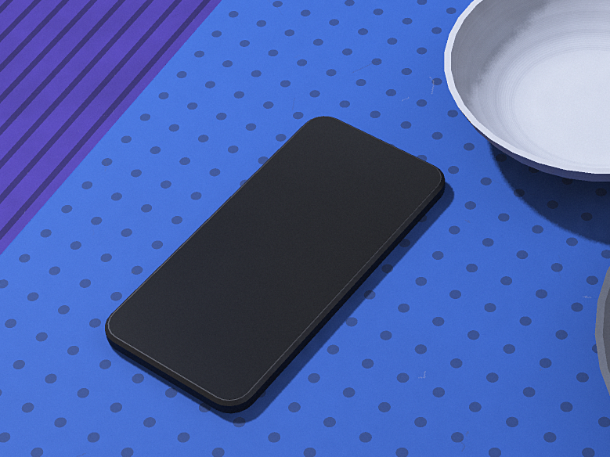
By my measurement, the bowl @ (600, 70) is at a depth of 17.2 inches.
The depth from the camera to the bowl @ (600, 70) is 17.2 inches.
